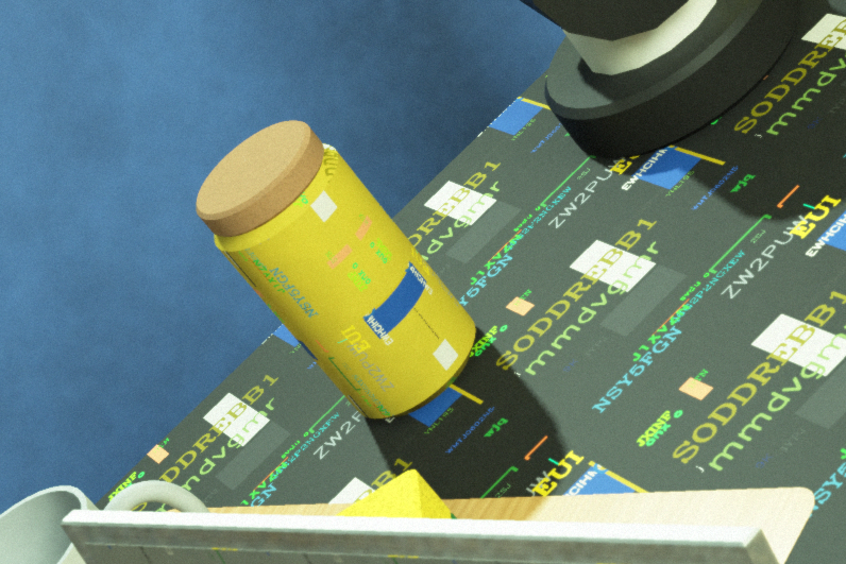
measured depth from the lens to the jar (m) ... 1.2
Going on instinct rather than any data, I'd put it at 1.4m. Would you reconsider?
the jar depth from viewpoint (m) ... 1.2
